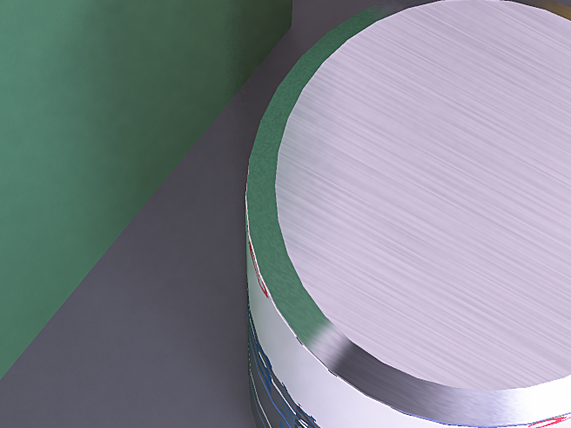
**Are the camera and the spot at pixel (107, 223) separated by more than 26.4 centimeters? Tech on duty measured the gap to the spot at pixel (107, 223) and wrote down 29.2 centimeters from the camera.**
yes

